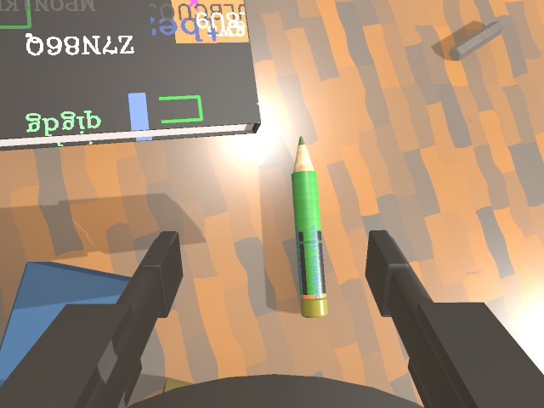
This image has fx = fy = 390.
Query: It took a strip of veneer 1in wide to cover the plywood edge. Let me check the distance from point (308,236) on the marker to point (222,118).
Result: Approx. 3in.
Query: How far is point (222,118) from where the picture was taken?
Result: Approx. 7.8in.
